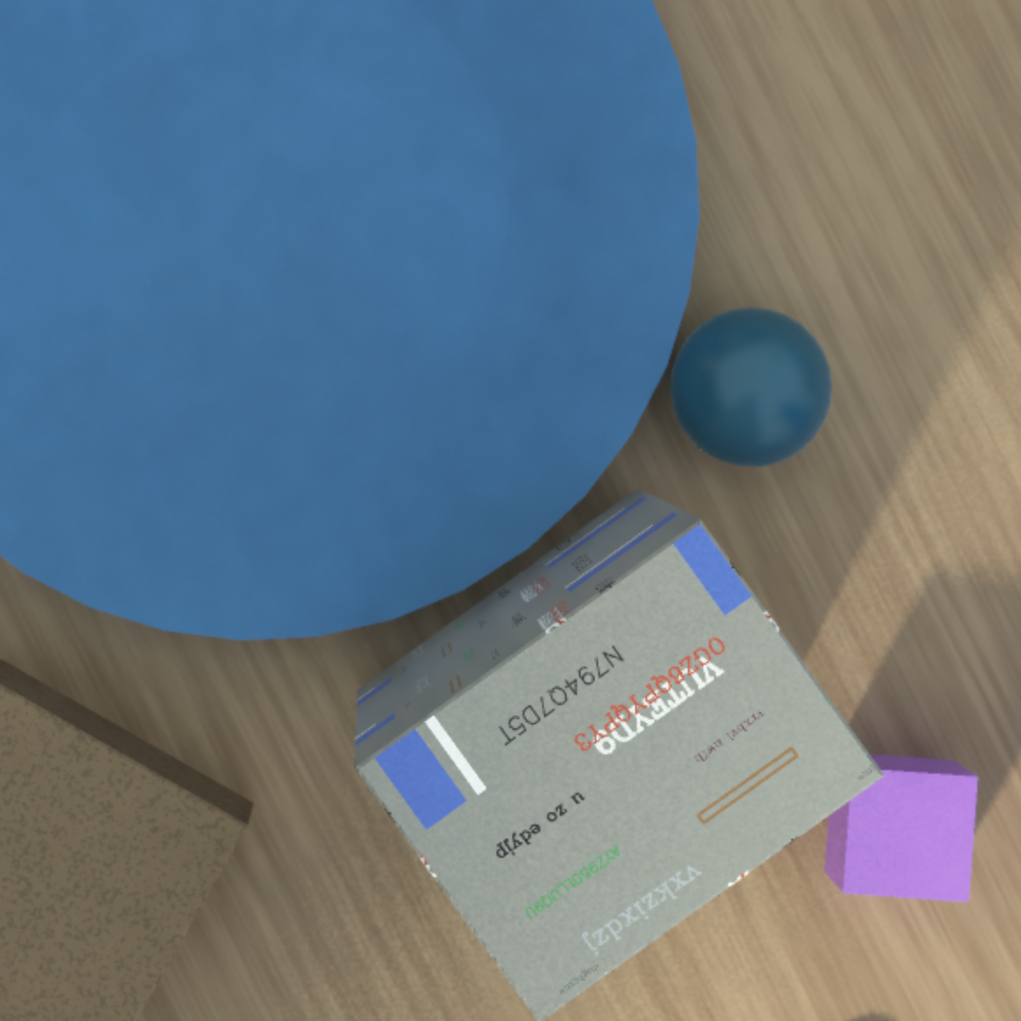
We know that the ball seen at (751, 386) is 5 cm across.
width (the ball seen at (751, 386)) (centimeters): 5
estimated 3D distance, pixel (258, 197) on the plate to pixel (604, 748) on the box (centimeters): 26
